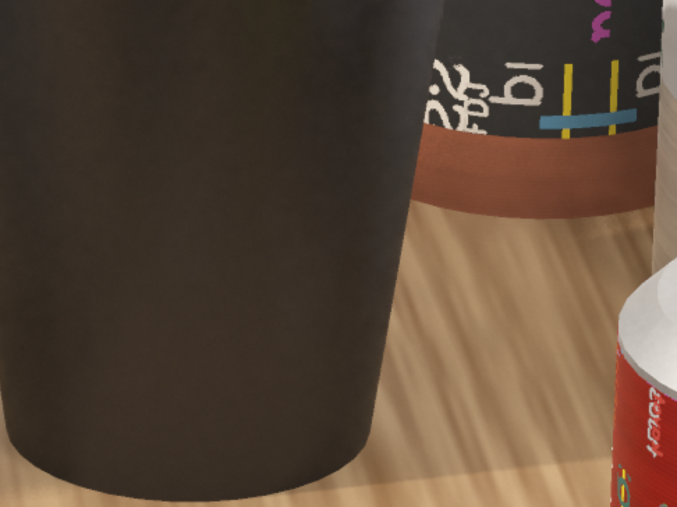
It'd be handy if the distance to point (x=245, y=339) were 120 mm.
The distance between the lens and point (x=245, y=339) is 844 mm.
